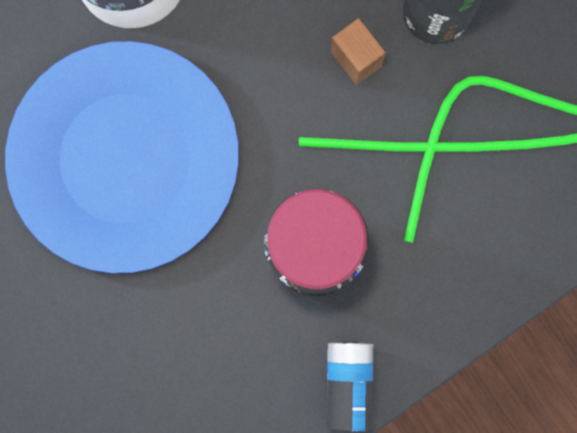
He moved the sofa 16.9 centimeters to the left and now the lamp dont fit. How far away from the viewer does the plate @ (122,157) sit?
69.1 centimeters.
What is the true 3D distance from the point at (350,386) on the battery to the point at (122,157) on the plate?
24.5 centimeters.
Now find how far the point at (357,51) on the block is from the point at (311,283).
18.7 centimeters.
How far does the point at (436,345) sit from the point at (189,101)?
26.3 centimeters.
